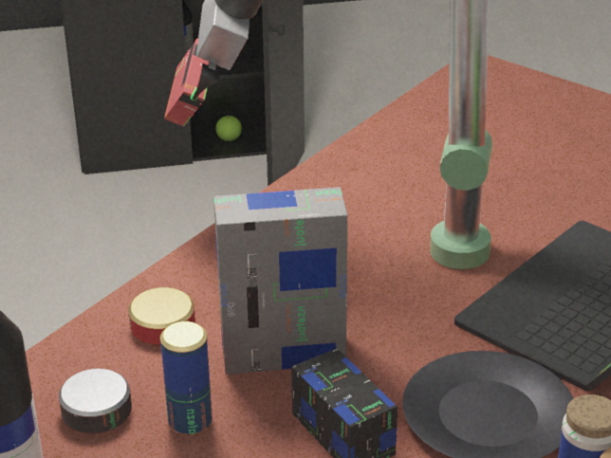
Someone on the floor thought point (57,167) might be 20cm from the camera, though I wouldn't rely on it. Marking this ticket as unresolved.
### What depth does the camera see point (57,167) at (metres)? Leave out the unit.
3.67

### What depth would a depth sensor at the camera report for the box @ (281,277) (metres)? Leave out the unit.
1.62

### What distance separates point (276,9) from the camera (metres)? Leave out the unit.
3.25

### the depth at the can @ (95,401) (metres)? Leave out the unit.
1.61

